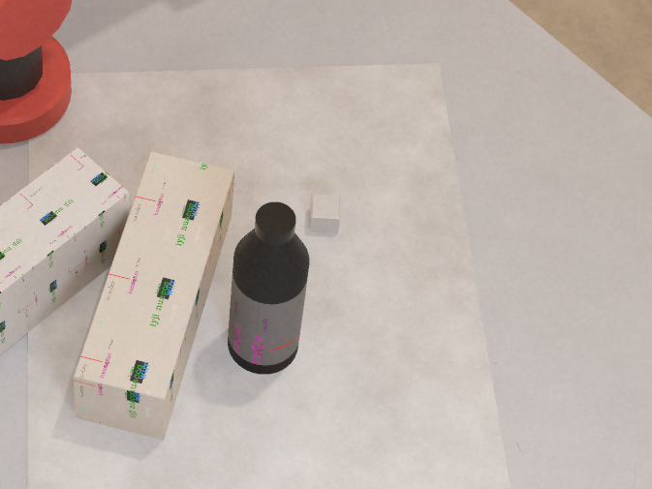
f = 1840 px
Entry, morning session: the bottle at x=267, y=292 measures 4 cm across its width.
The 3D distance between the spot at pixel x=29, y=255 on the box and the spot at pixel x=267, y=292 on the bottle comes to 14 cm.
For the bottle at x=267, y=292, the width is 4 cm.
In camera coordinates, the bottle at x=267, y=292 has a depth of 99 cm.
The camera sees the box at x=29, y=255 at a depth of 104 cm.
